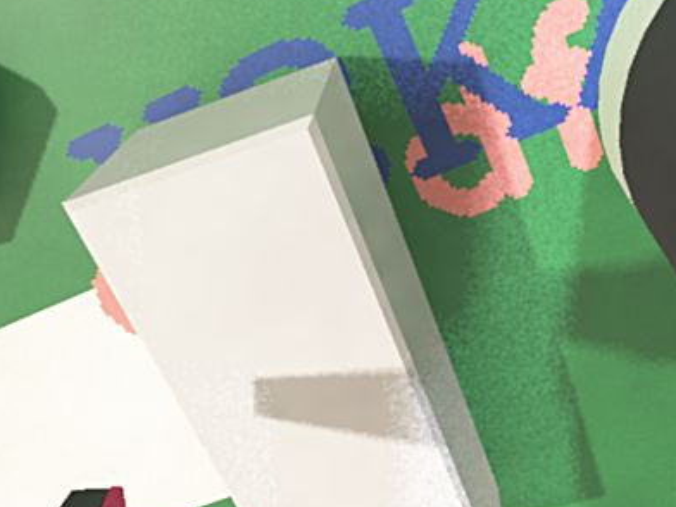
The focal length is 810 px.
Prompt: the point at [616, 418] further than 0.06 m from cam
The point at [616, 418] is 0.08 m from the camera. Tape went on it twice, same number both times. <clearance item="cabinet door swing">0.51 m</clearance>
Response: Yes

